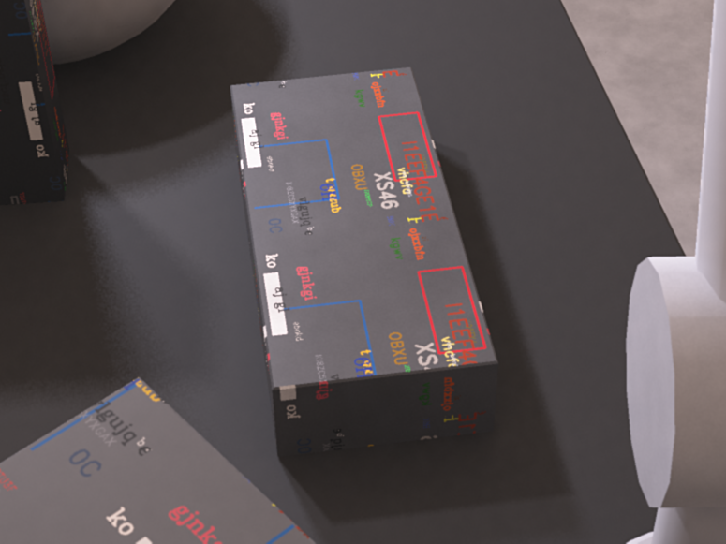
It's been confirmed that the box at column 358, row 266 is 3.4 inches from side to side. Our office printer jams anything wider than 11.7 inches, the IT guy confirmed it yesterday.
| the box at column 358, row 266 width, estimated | 3.4 inches |
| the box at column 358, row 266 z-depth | 23.6 inches |
